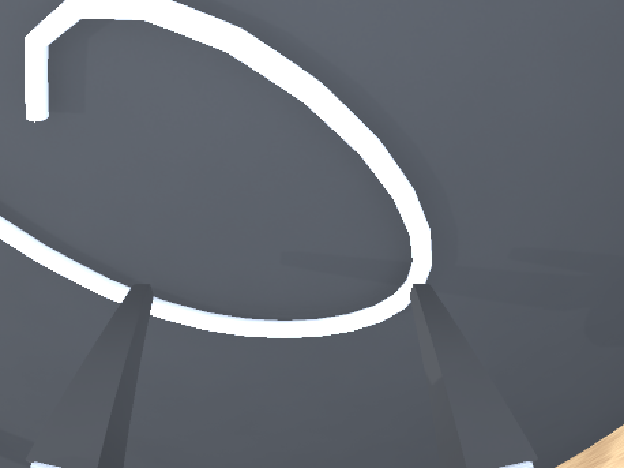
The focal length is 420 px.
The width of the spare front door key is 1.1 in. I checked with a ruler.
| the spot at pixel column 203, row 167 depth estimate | 3.7 in |
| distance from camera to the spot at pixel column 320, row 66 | 3.2 in |
